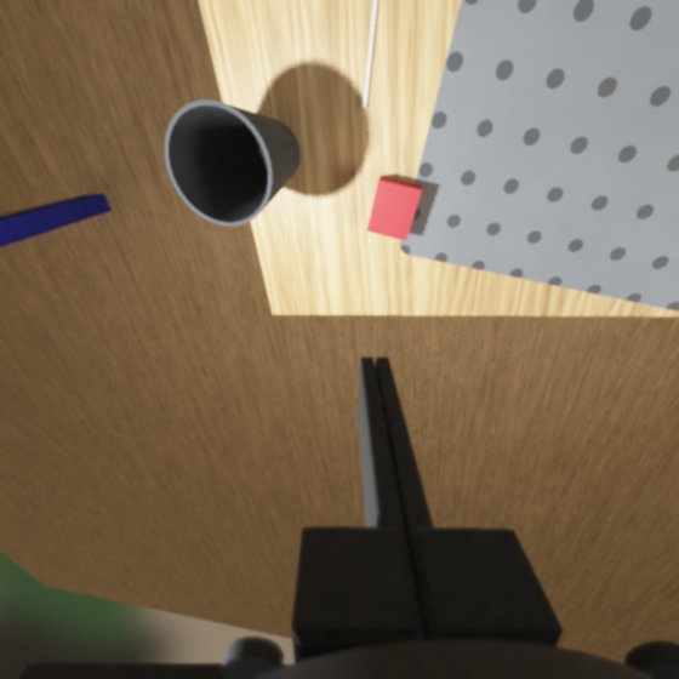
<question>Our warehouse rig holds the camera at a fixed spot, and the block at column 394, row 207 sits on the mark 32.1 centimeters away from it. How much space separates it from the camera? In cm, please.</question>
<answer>32.1cm</answer>
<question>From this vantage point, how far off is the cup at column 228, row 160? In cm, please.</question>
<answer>31.4cm</answer>
